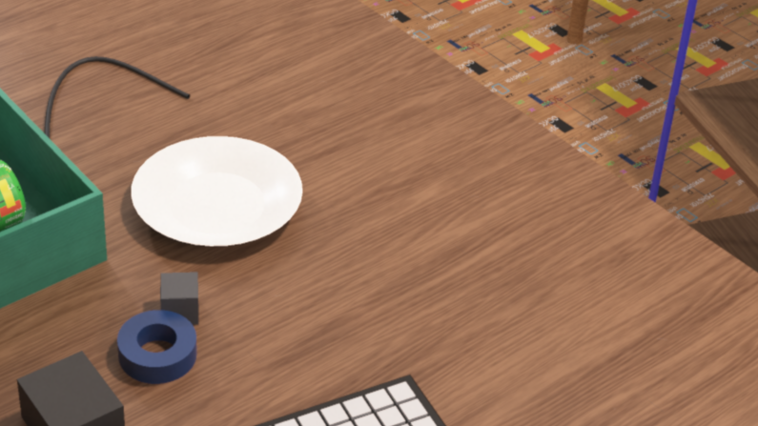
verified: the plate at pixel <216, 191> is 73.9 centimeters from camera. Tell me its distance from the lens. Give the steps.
Distance: about 73.9 cm (as stated)
Answer: 73.9 cm
